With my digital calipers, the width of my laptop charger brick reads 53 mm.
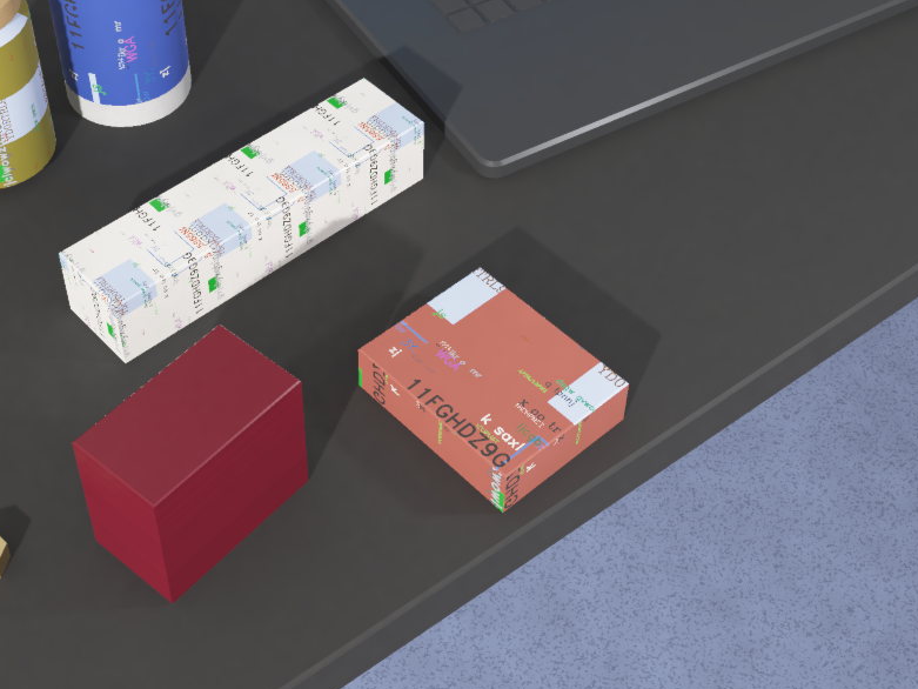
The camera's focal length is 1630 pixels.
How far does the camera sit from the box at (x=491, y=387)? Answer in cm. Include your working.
Physical size: about 9.8 cm
Edges: (413, 313), (574, 455)
Size in pixels = sqrt((574 - 413)^2 + (455 - 313)^2) = 215 px
Distance from the camera = focal length * physical size / size in pixels = 1630 * 9.8 / 215 = 74.3 cm
